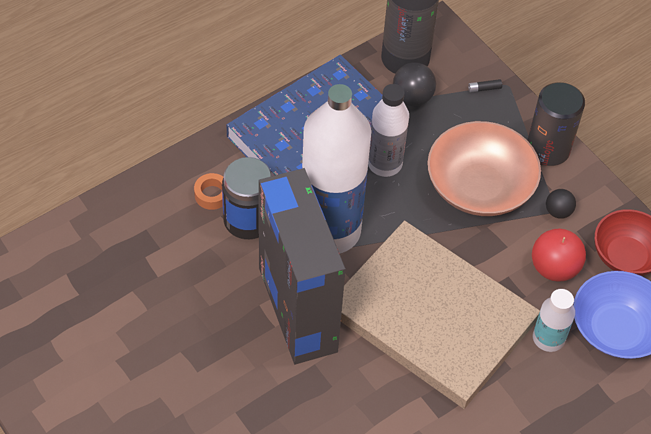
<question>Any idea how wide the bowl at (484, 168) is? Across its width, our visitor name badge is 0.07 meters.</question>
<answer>~0.16 meters</answer>
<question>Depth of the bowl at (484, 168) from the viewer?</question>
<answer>~2.11 meters</answer>
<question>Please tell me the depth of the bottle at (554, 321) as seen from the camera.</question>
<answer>~1.89 meters</answer>
